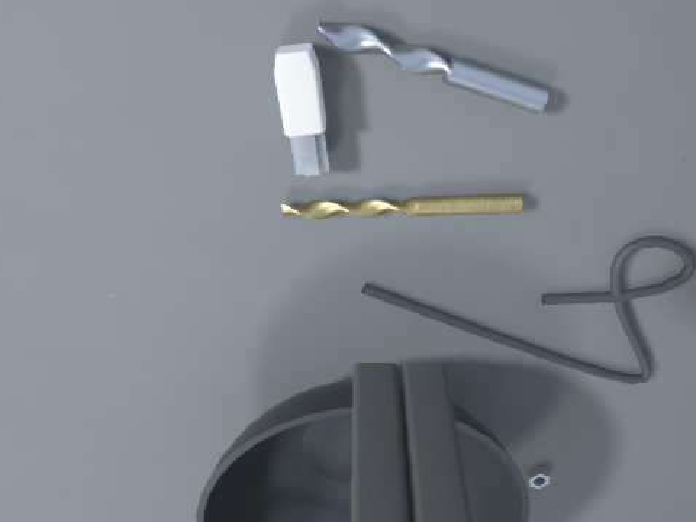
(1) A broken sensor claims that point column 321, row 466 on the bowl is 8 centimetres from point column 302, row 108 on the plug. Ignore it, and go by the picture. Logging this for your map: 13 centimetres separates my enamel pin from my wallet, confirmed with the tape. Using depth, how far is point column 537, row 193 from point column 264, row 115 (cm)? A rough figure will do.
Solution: 10 centimetres
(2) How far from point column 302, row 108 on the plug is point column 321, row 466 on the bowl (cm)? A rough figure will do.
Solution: 18 centimetres
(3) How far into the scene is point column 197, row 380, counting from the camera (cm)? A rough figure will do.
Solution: 27 centimetres
